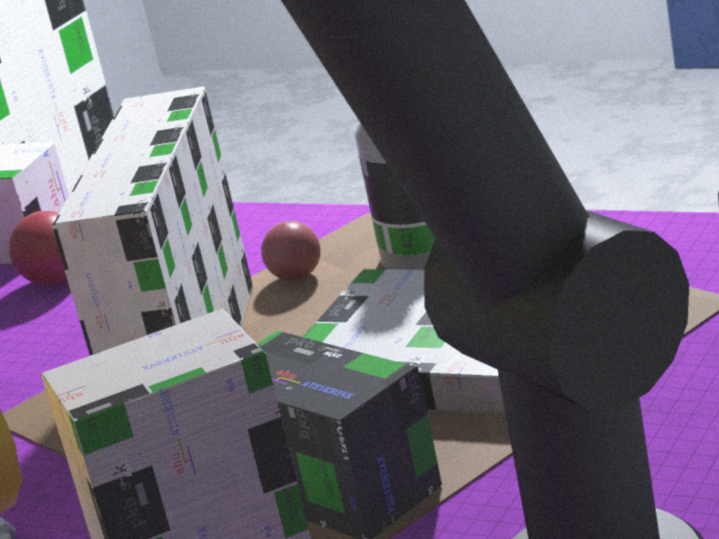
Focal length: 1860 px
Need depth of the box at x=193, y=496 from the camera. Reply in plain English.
34.6 in from the camera.
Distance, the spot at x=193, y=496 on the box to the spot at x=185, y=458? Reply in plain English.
That's roughly 0.8 in.
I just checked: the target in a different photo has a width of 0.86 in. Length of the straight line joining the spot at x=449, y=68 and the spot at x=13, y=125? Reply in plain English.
It comes to 78.6 in.
